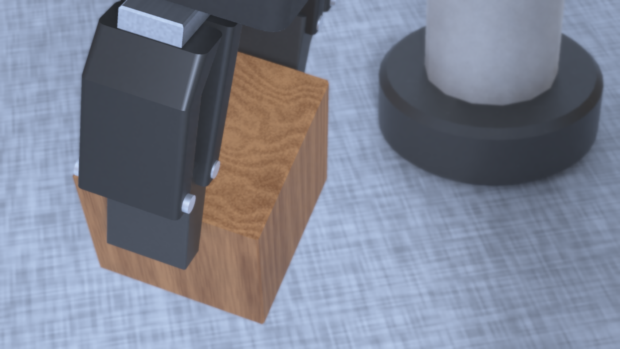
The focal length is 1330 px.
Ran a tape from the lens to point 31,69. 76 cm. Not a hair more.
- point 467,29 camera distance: 63.6 cm
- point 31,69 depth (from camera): 76 cm
